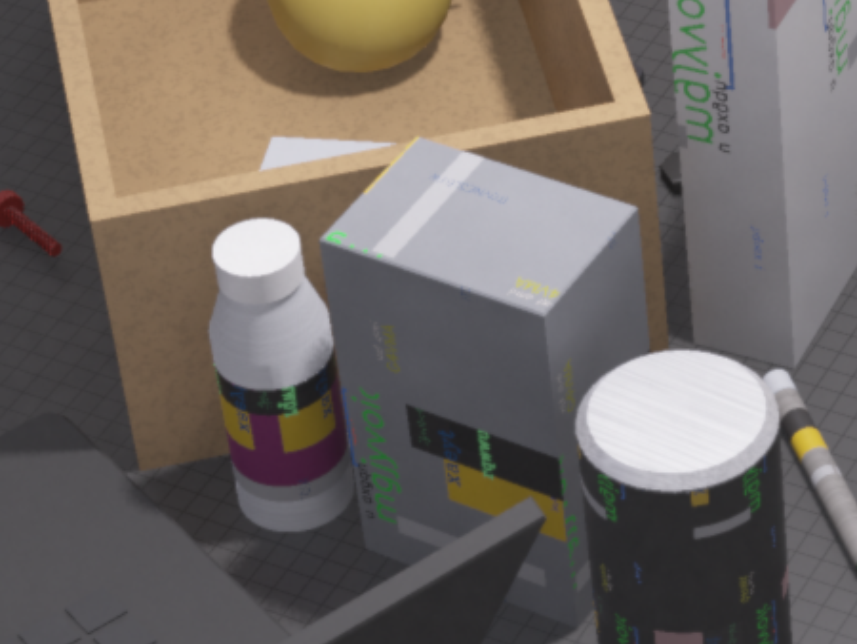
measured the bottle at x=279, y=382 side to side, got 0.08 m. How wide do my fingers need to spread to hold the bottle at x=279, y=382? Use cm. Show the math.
Actual span = 8.0 cm (given)
There's nothing to calculate: the width is 8.0 cm.
